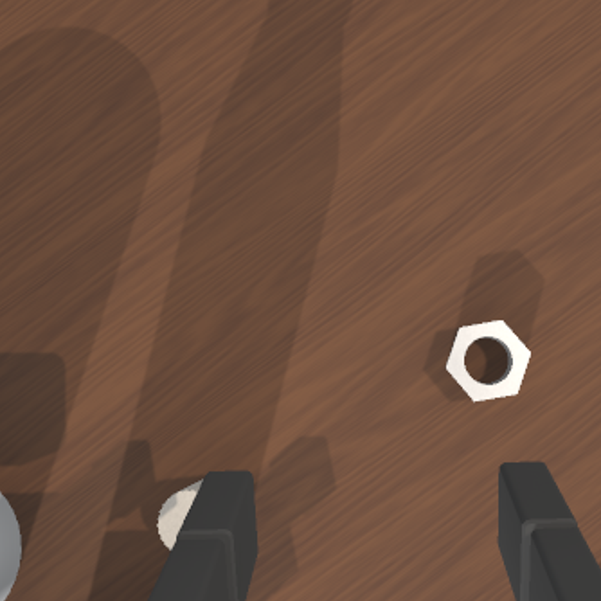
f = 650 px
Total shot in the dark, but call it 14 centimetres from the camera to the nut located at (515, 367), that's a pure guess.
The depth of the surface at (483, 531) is 22.7 centimetres.
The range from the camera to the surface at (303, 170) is 25.2 centimetres.
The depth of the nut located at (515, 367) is 21.6 centimetres.
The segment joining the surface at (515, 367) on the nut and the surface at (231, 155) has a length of 13.6 centimetres.
